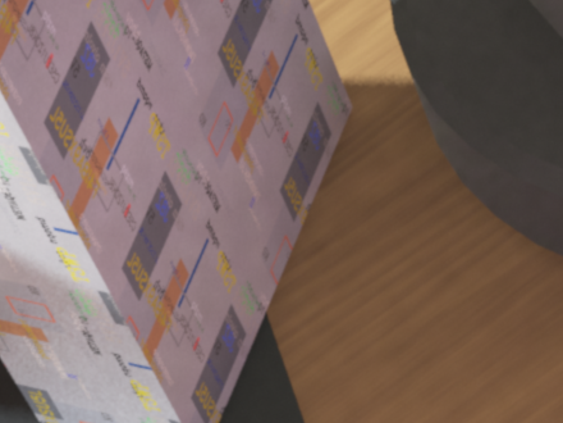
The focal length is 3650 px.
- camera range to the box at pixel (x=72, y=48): 67 centimeters
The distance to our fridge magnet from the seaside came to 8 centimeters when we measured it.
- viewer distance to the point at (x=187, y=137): 73 centimeters
